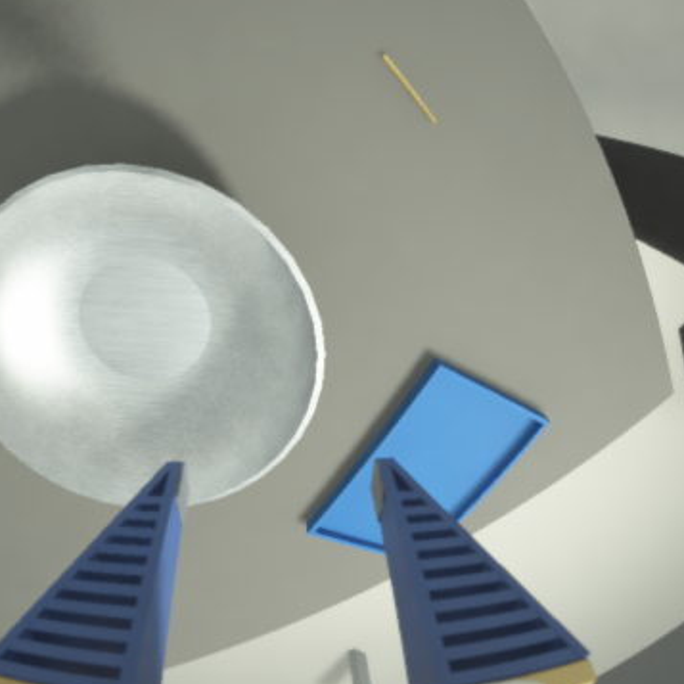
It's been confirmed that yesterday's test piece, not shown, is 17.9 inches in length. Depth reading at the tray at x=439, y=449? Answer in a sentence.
The distance between the lens and the tray at x=439, y=449 is 13.4 inches.
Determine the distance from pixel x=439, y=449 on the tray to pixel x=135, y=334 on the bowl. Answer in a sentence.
The direct distance between pixel x=439, y=449 on the tray and pixel x=135, y=334 on the bowl works out to 8.5 inches.
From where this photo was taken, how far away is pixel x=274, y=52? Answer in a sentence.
Pixel x=274, y=52 has a depth from the camera of 8.3 inches.
